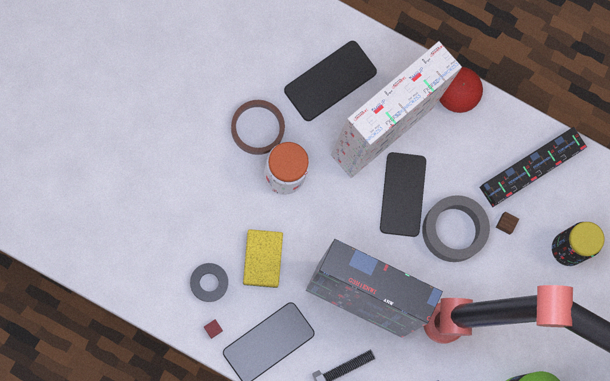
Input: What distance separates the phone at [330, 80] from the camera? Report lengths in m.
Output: 2.86 m.
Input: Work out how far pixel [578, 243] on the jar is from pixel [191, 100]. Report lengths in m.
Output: 0.7 m.
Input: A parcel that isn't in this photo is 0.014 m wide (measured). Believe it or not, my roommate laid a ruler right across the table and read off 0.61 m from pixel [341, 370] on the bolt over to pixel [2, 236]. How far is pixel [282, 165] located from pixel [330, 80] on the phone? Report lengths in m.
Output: 0.23 m.
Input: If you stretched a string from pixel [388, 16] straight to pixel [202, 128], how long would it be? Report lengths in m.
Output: 0.82 m.
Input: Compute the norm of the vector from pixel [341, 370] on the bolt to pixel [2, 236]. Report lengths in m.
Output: 0.61 m.
